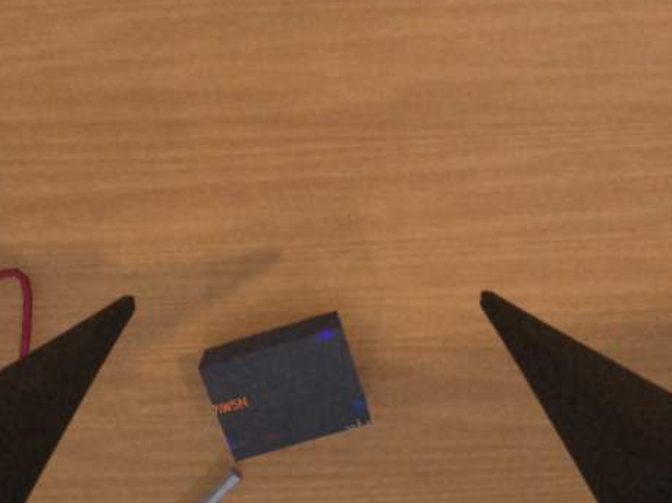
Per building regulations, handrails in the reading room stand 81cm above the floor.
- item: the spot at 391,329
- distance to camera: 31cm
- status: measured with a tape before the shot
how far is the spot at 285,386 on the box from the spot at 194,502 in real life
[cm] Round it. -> 11cm
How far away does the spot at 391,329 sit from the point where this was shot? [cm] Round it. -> 31cm
